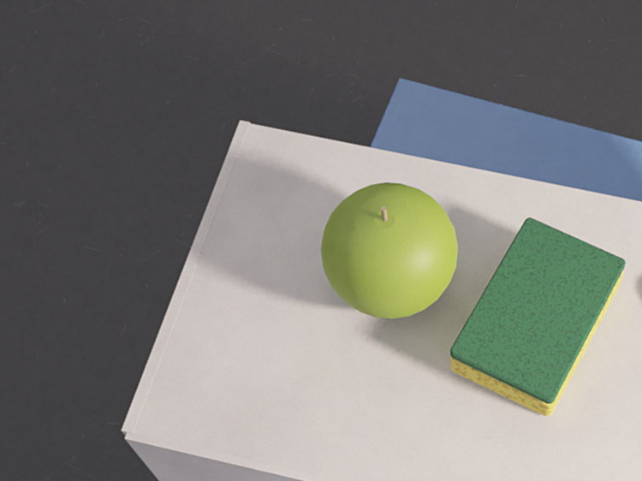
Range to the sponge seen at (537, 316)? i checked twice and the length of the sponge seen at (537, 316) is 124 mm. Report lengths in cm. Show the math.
Real span ≈ 12.4 cm, as given
Edges: (495, 391), (576, 238)
Apparent span = √((576 - 495)² + (391 - 238)²) = 173 px
Focal length ≈ 1190 px
Distance from the camera = focal length · real span / apparent span = 1190 · 12.4 / 173 = 85.3 cm
